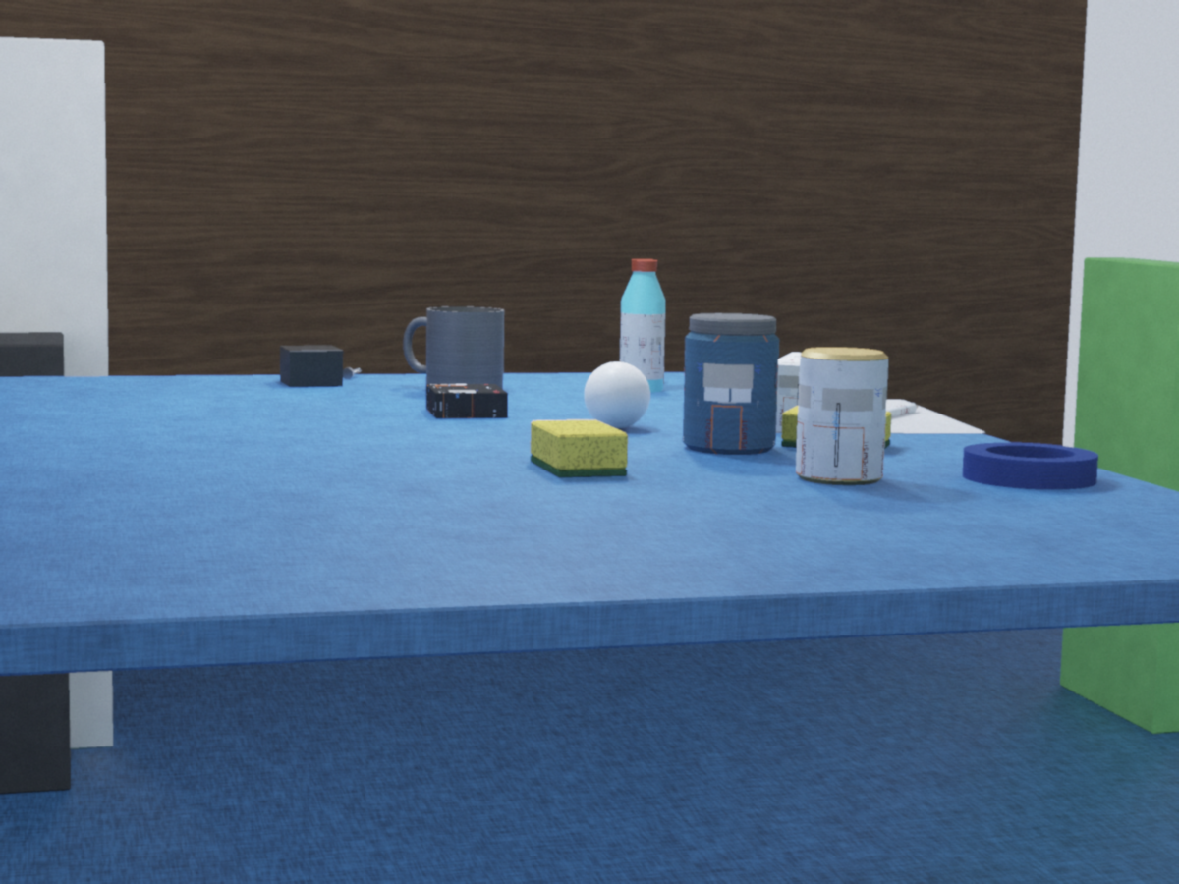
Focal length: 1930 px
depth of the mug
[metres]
2.19 m

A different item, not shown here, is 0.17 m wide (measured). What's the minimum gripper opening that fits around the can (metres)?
0.07 m

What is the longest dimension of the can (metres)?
0.11 m

